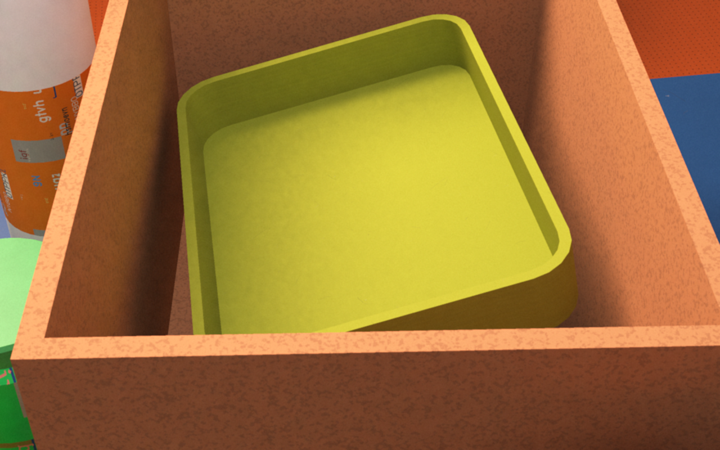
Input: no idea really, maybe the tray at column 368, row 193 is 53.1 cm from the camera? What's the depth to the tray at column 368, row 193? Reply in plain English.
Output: Measured from the camera, the tray at column 368, row 193 is 62.1 cm away.
